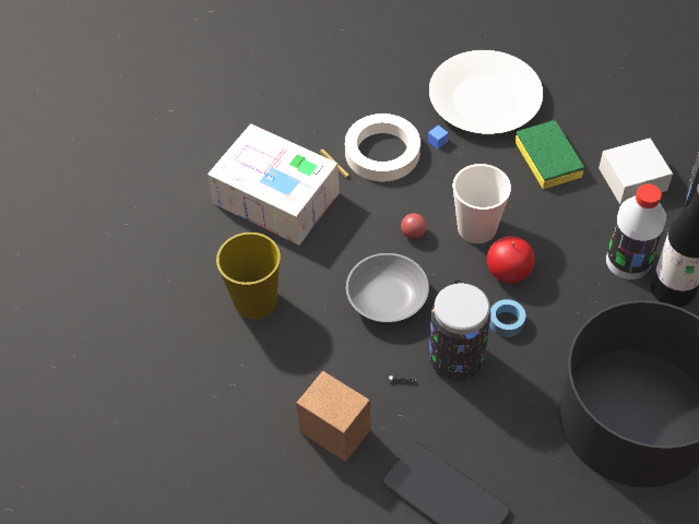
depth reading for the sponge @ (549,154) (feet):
5.5
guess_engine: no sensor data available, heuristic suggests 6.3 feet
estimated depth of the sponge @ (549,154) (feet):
5.5
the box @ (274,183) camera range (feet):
5.3
